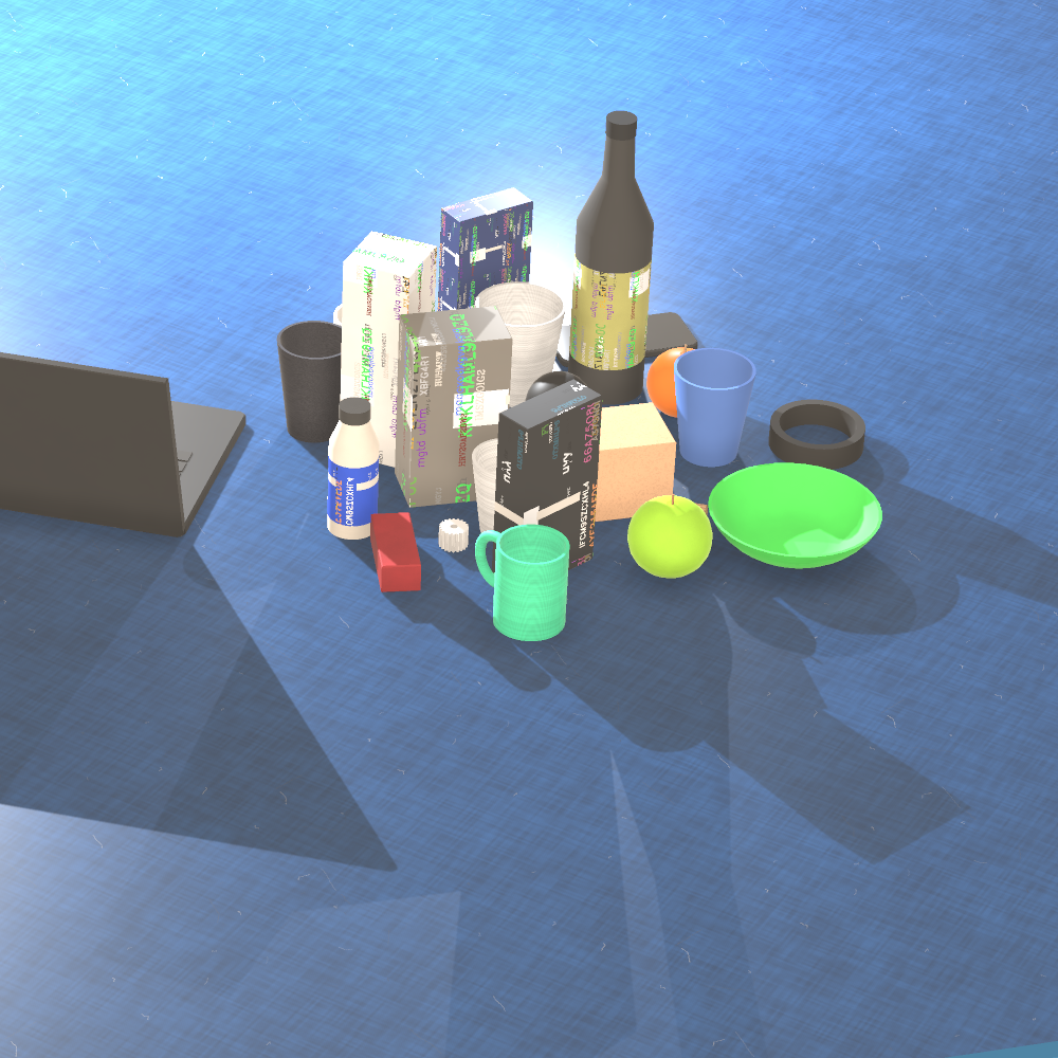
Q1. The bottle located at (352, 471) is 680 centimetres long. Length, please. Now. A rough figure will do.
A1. It looks closer to 14 centimetres, so I'd double-check that 680 centimetres.

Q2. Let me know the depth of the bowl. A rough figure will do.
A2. 388 centimetres

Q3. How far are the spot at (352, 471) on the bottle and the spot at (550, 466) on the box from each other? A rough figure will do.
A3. 20 centimetres

